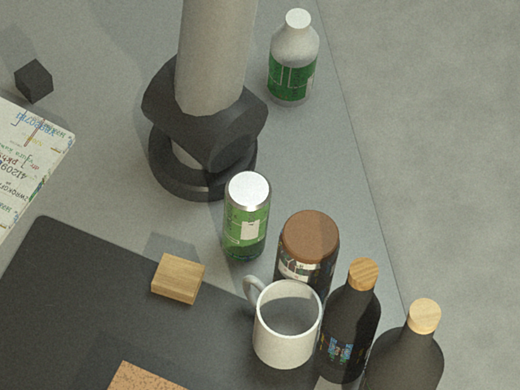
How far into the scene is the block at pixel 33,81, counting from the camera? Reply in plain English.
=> The block at pixel 33,81 sits about 1.79 metres away.
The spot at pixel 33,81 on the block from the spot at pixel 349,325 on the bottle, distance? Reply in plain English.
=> That's roughly 0.54 metres.
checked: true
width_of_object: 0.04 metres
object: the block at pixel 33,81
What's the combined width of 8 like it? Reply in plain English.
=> That would be 0.32 metres.
